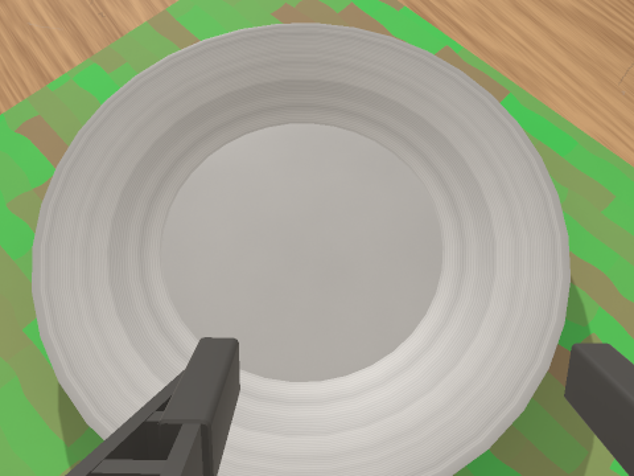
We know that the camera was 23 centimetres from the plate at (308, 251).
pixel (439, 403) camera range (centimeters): 19
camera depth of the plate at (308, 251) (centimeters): 23
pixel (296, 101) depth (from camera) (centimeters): 26
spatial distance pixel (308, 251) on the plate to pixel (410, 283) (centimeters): 5
